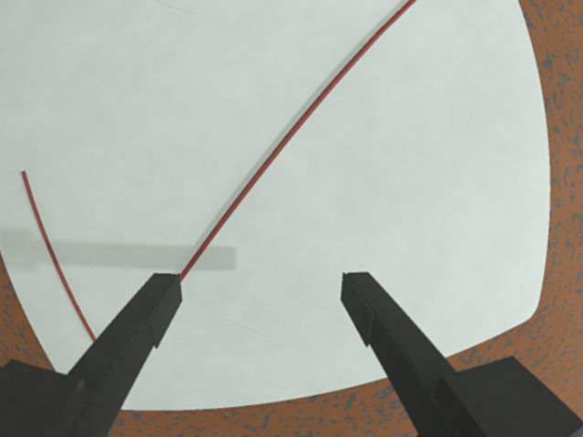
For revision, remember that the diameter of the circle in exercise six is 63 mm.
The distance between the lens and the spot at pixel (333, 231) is 164 mm.
